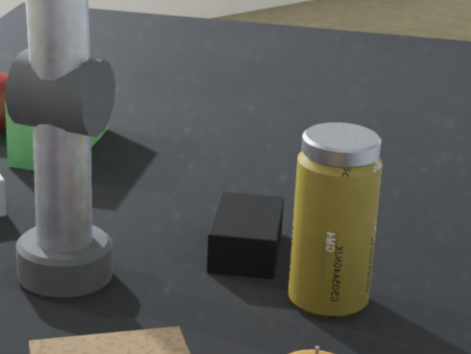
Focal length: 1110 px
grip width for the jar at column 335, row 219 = 2.4 inches.
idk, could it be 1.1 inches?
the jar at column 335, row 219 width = 2.4 inches.
